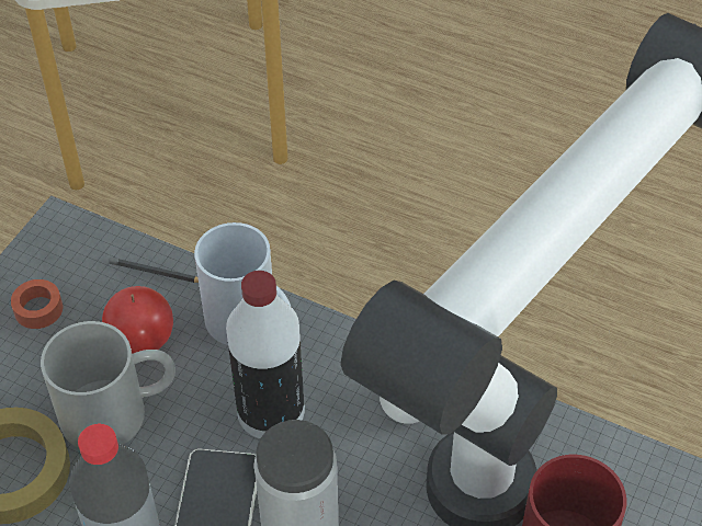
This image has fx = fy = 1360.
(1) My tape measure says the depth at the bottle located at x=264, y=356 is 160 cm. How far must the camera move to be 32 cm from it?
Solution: Going by the figure you gave, it's 128 cm.
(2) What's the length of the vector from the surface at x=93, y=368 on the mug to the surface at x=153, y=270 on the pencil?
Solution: Straight line: 19.5 cm.
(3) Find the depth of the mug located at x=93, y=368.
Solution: The camera is 177.4 cm from the mug located at x=93, y=368.
